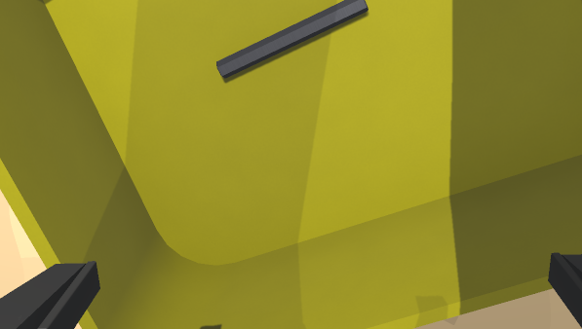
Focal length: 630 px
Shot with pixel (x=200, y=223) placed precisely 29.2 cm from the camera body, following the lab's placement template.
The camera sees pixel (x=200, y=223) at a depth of 29.2 cm.
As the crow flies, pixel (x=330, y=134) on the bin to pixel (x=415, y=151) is 3.8 cm.
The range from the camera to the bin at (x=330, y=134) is 27.5 cm.
